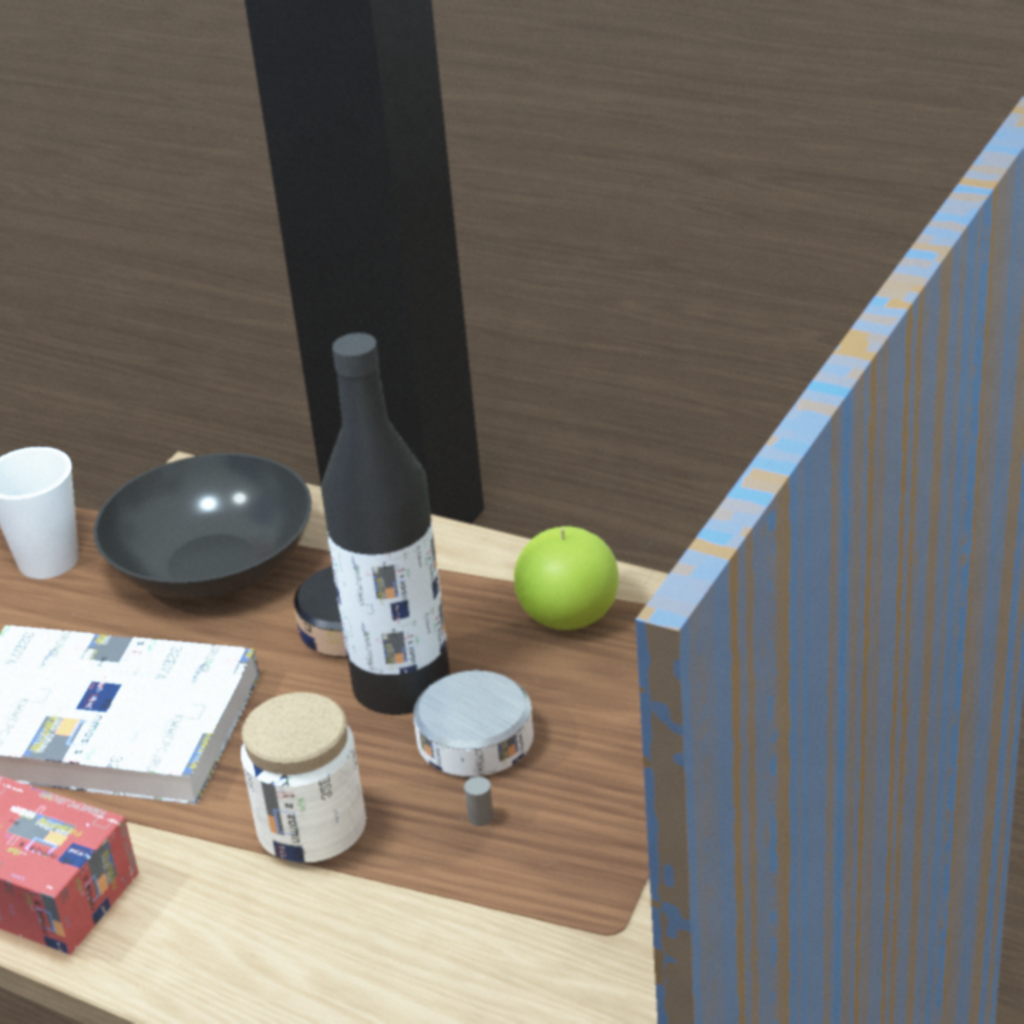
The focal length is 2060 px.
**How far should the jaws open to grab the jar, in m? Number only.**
0.08

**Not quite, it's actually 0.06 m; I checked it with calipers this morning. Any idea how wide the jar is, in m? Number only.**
0.06

